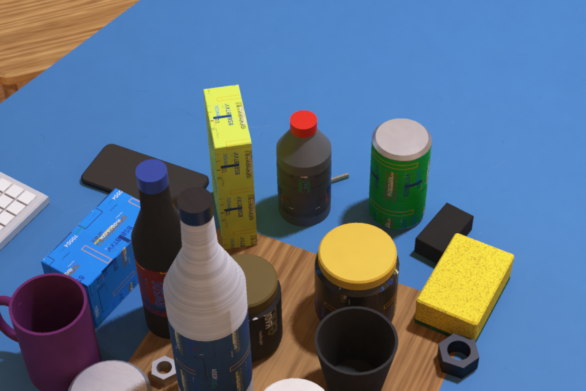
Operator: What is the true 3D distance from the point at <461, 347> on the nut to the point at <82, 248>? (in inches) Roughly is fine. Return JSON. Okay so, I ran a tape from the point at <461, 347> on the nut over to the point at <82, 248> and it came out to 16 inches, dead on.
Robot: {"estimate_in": 16}
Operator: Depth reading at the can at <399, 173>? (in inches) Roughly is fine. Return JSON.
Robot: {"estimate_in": 50}
